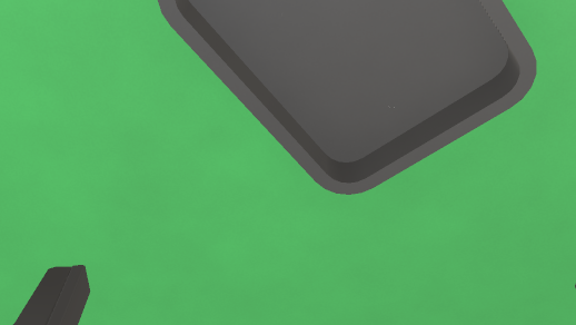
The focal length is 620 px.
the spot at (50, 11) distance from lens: 21 cm
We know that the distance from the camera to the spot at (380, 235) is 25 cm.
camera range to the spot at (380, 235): 25 cm
